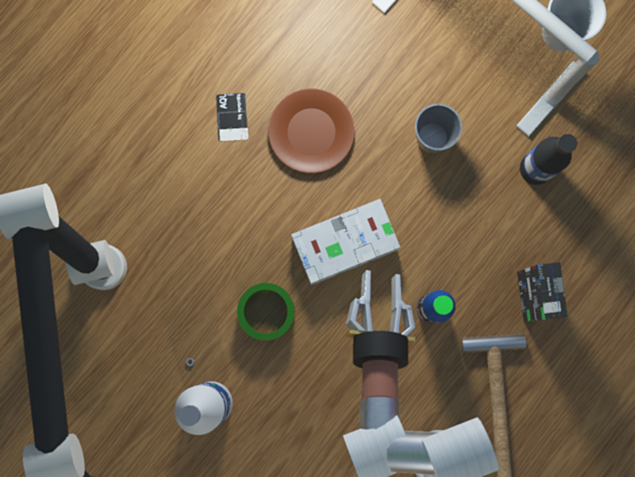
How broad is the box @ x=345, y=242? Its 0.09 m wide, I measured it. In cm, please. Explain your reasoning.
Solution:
Actual span = 9.0 cm (given)
So the width is 9.0 cm.
